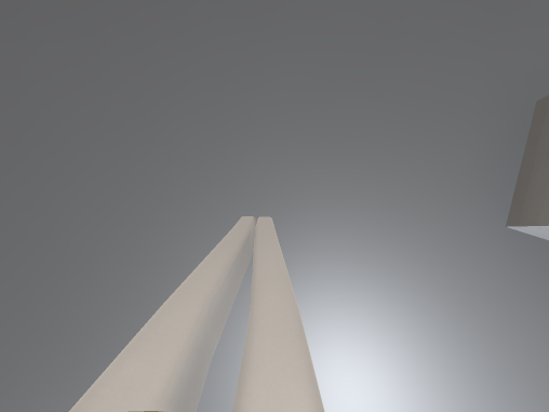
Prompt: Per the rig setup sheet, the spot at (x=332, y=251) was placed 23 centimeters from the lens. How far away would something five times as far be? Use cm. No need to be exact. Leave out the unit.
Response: 115

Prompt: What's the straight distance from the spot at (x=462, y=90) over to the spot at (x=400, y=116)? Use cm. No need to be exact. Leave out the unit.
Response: 6

